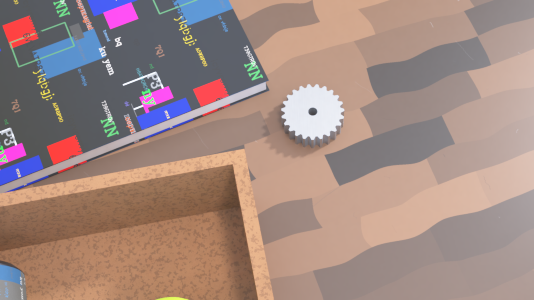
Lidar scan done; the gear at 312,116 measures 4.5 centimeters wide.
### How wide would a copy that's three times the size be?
13.5 centimeters.

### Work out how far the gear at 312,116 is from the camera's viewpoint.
69.2 centimeters.

